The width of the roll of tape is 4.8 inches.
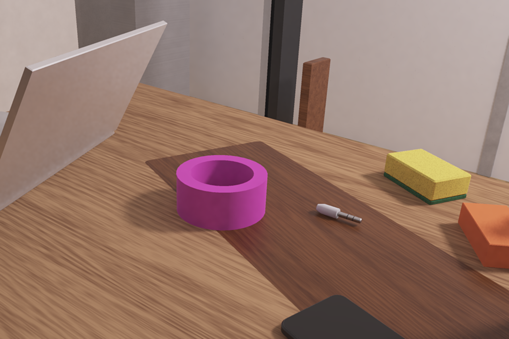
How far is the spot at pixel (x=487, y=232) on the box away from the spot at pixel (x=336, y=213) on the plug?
About 7.7 inches.
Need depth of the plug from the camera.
About 29.6 inches.
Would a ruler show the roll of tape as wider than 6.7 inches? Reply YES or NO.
NO.
